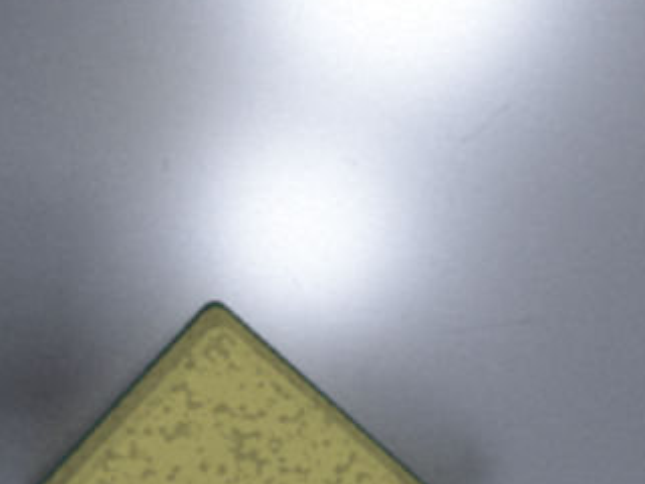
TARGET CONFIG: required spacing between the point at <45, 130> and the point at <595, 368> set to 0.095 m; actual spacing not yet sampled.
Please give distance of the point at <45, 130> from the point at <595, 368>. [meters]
0.112 m
